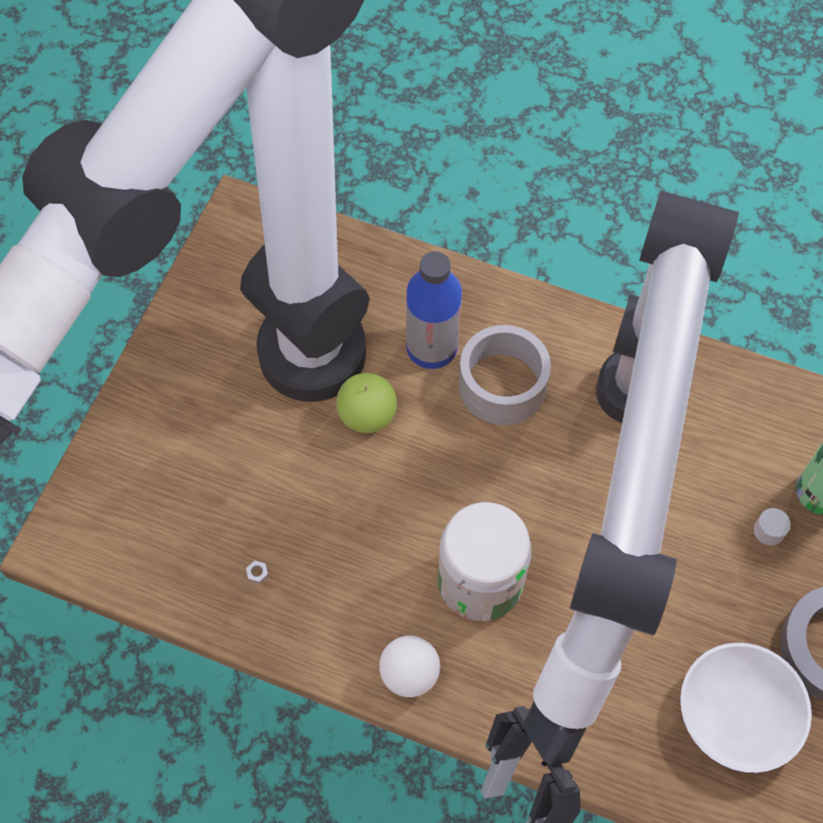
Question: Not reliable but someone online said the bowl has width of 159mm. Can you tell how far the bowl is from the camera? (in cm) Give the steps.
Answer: Real size ≈ 12.0 cm
Endpoints: (697, 659), (794, 756)
Apparent size = √((794 - 697)² + (756 - 659)²) = 137 px
Focal length ≈ 1290 px
Depth = focal length × real size / apparent size = 1290 × 12.0 / 137 = 113.0 cm
